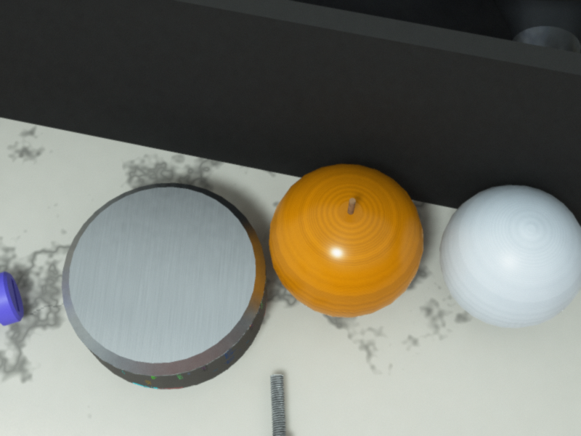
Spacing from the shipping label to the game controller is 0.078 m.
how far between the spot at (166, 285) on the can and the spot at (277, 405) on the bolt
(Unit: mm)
69mm
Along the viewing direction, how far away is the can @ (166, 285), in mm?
337mm
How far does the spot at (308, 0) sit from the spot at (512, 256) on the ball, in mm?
190mm
